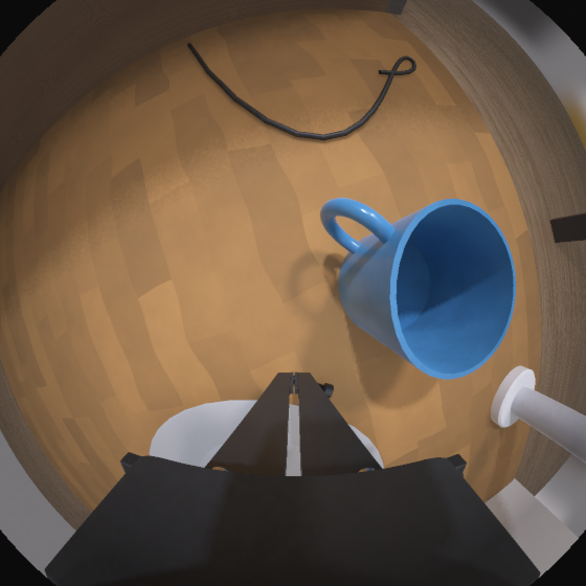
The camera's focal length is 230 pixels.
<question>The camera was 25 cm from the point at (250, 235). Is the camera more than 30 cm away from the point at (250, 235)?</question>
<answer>no</answer>
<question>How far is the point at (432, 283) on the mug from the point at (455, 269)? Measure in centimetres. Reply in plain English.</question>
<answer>I get 5 cm.</answer>
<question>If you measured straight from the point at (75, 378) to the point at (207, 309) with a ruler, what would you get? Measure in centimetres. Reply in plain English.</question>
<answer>Straight line: 30 cm.</answer>
